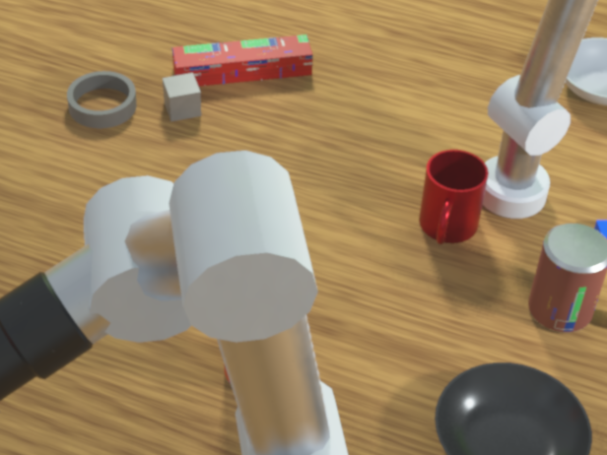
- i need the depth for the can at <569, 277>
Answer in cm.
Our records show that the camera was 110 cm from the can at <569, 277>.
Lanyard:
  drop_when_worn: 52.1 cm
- 110 cm
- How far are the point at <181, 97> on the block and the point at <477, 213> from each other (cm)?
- about 37.1 cm
